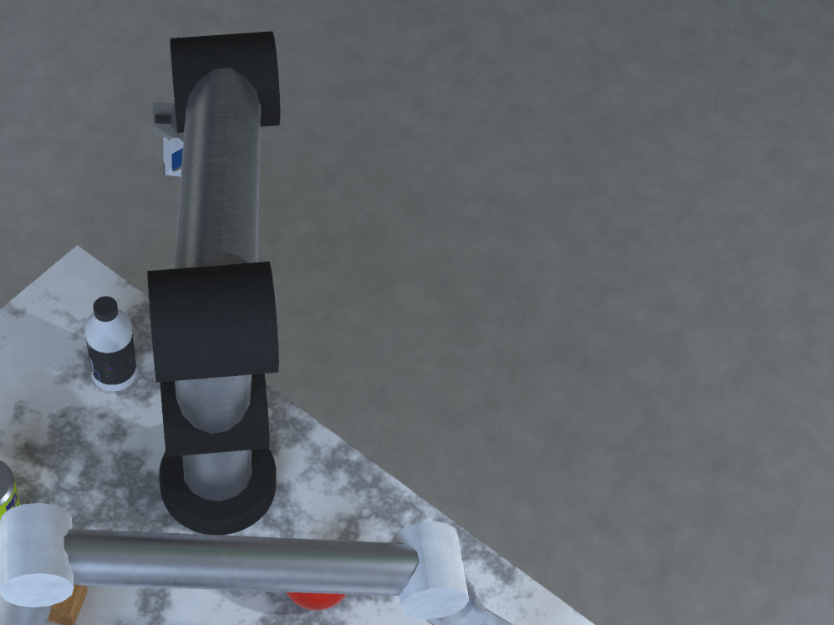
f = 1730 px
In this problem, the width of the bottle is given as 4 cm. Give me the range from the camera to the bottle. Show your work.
True size ≈ 4.0 cm (your figure)
Edges: (87, 346), (133, 340)
Apparent size = √((133 − 87)² + (346 − 340)²) = 46 px
Distance from the camera = focal length × true size / apparent size = 1730 × 4.0 / 46 = 150.4 cm
